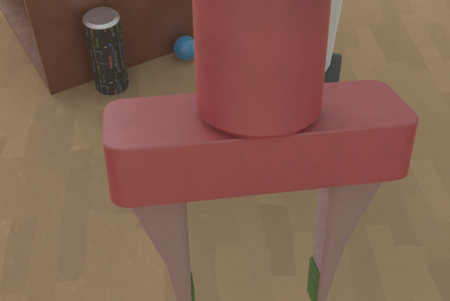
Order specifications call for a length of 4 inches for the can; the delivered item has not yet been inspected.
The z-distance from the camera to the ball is 37 inches.
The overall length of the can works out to 5 inches.
